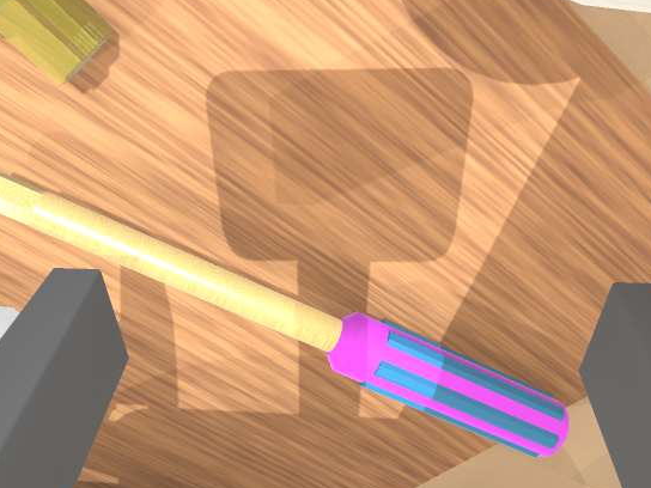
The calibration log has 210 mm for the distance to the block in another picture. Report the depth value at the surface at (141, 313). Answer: ~147 mm
